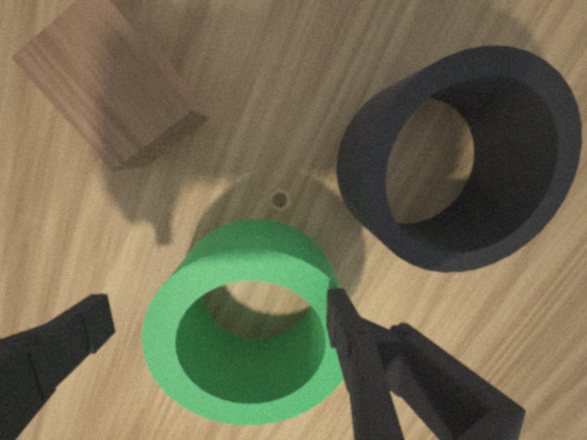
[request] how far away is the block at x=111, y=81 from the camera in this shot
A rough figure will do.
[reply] ~0.1 metres
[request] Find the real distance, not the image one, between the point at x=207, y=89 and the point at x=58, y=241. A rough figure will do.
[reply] ~0.13 metres
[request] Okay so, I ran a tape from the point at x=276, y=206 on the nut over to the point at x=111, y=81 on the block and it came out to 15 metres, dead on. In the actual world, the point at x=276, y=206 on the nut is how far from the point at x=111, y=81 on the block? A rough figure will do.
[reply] About 0.1 metres, going by the photo. Is 15 metres a typo?
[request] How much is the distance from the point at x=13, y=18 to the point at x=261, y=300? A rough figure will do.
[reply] ~0.2 metres
